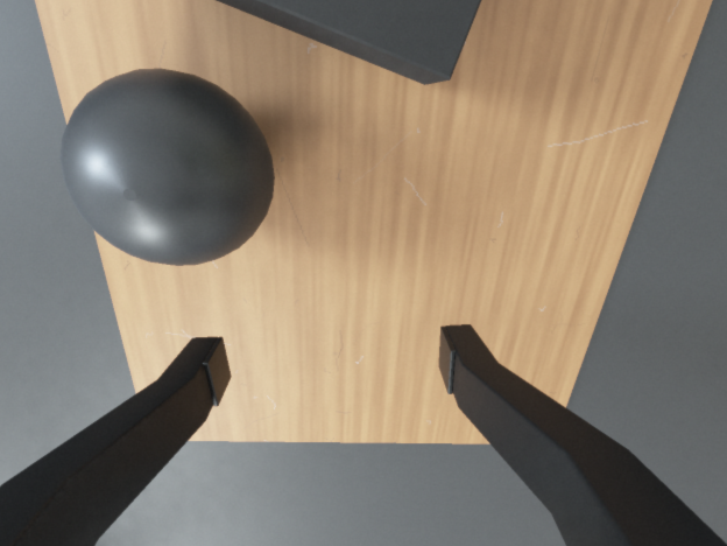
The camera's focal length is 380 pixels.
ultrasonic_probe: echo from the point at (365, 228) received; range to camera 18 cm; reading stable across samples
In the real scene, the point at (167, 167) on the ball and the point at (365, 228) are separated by 9.4 cm, point to point.
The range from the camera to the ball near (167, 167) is 10.4 cm.
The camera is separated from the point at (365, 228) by 18 cm.
